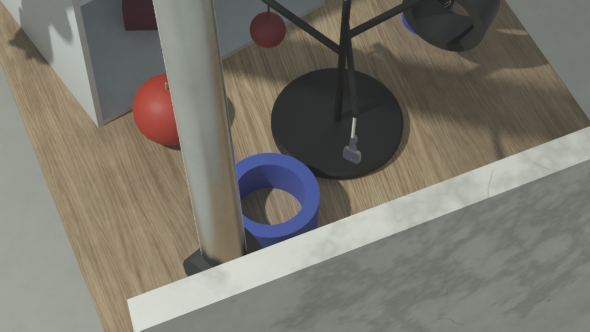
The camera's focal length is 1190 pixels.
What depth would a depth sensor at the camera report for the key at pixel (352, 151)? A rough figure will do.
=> 47 inches
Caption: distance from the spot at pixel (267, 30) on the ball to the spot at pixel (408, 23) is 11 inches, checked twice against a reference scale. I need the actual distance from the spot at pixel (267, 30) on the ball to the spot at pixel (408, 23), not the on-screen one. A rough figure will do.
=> 11 inches
